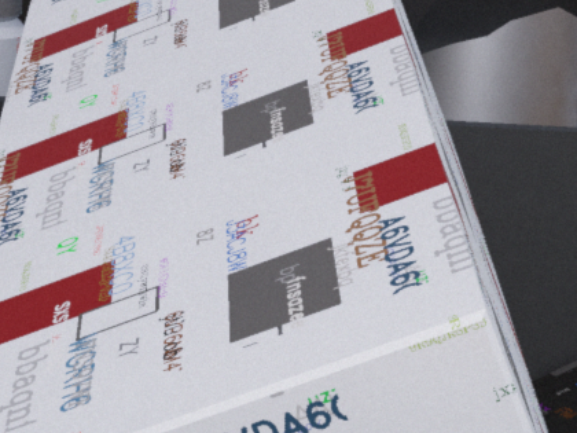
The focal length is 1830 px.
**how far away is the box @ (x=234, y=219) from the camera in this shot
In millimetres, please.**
Looks like 244 mm.

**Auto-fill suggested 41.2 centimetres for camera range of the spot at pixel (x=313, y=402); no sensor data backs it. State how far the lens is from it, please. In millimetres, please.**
It's roughly 202 mm from the lens.

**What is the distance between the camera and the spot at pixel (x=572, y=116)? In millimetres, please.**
It's 617 mm away.

